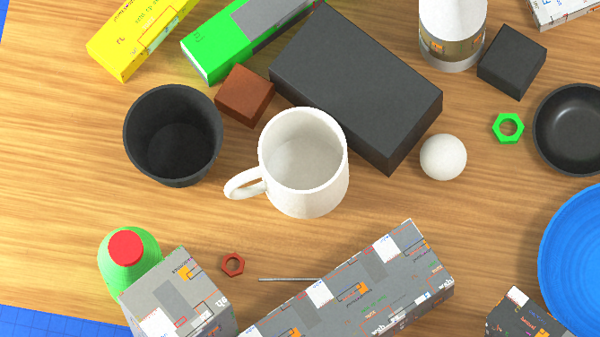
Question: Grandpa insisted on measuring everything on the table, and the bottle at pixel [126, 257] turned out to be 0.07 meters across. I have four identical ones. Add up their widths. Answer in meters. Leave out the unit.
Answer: 0.28

